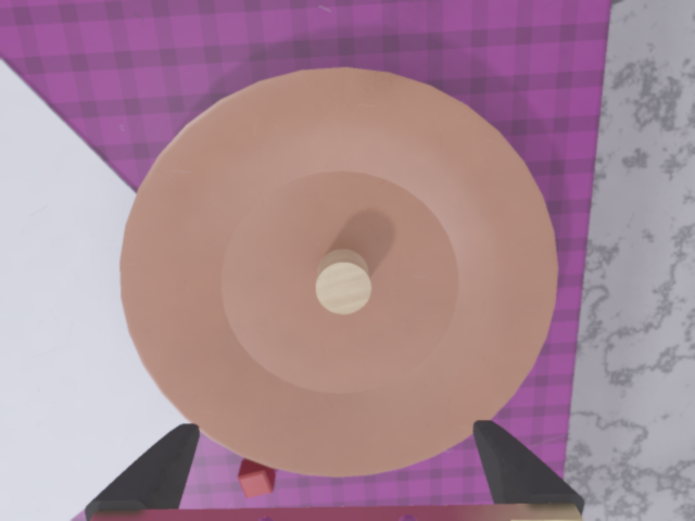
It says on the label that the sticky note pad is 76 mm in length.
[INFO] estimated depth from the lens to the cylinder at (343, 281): 262 mm
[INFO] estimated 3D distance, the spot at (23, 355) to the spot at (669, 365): 1205 mm
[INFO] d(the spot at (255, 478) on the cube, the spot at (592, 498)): 1169 mm
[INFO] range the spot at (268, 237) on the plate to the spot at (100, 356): 136 mm
